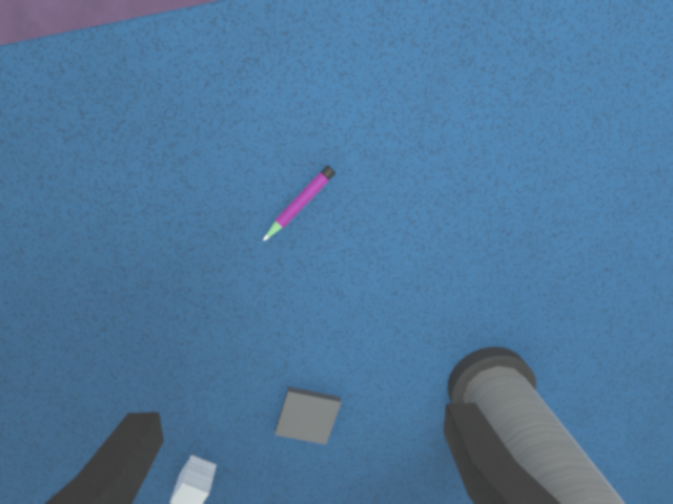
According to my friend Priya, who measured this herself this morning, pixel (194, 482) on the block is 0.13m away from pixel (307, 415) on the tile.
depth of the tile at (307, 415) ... 0.42m
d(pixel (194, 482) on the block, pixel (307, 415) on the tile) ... 0.13m
